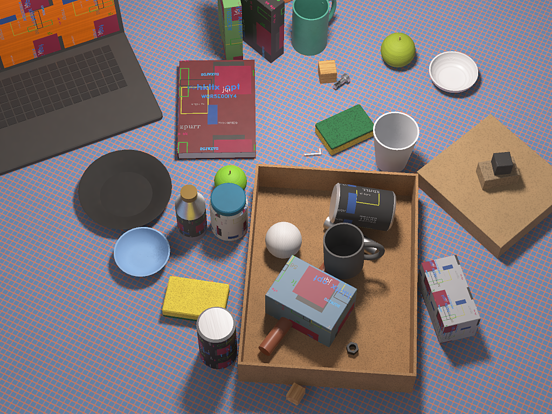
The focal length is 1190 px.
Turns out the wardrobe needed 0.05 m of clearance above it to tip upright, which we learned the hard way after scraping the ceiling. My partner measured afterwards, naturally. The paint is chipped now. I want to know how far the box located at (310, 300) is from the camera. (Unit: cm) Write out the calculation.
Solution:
True size ≈ 14.3 cm
Opposite edges: (274, 281), (346, 319)
Size in the image = √((346 − 274)² + (319 − 281)²) = 81 px
Depth = focal length × true size ÷ size in the image = 1190 × 14.3 ÷ 81 = 210.1 cm
